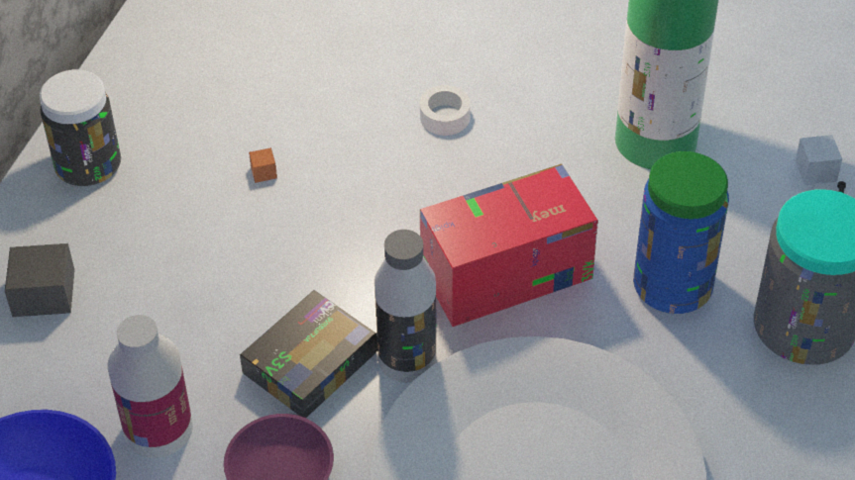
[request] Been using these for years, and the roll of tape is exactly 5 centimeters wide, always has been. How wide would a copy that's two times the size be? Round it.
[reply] 10 centimeters
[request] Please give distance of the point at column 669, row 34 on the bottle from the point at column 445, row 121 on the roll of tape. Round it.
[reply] 27 centimeters
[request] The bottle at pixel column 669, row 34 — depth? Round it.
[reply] 156 centimeters
